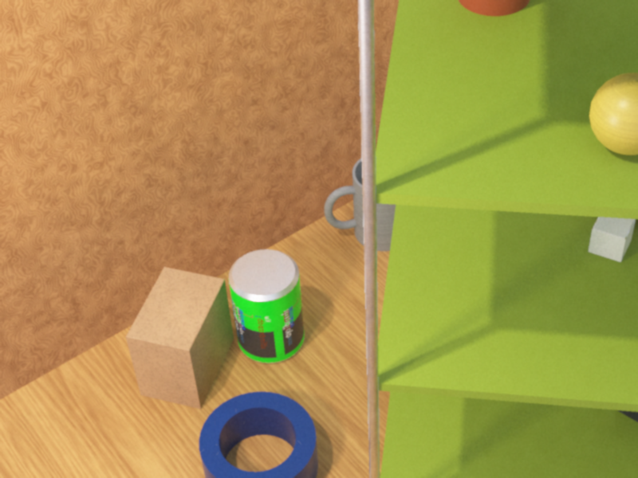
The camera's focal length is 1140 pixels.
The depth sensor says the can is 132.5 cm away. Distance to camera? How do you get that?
Distance from the camera ~ 132.5 cm (as stated)
There's nothing to calculate: the depth is 132.5 cm.
